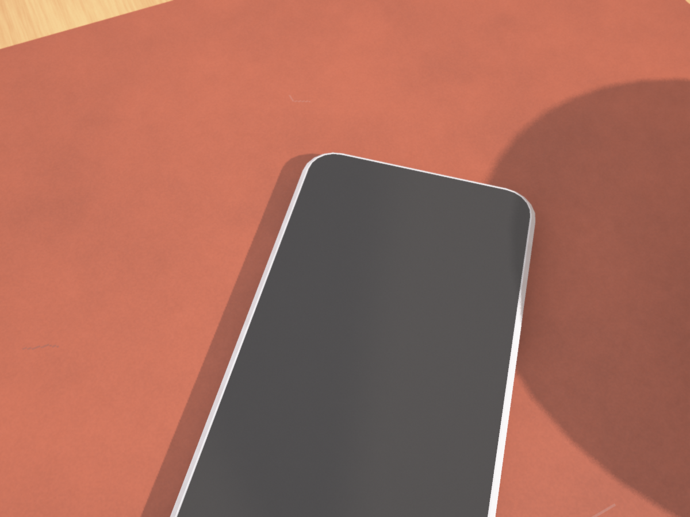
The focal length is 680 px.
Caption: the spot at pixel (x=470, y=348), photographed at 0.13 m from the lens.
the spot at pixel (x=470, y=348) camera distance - 0.13 m
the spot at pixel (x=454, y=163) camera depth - 0.16 m
